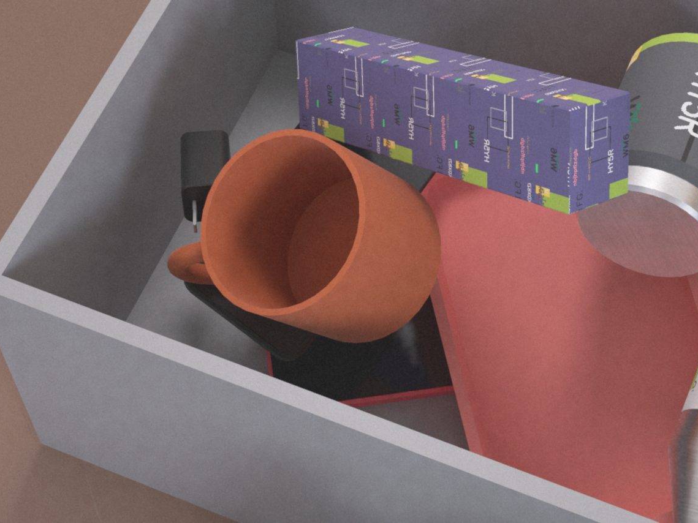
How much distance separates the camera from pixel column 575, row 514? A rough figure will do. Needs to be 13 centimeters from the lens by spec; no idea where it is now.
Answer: About 64 centimeters.
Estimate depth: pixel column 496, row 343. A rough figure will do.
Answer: About 83 centimeters.
